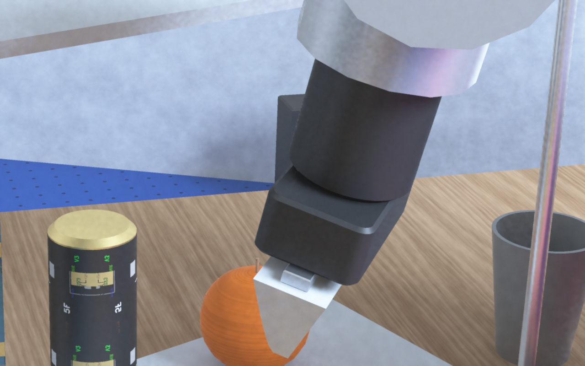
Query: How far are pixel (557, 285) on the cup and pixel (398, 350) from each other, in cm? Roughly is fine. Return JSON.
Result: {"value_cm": 12}
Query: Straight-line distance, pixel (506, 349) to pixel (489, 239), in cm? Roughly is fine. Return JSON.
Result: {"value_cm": 22}
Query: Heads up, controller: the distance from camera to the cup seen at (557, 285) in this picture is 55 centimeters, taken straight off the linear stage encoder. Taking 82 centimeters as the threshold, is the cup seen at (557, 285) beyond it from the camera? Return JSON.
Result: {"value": false}
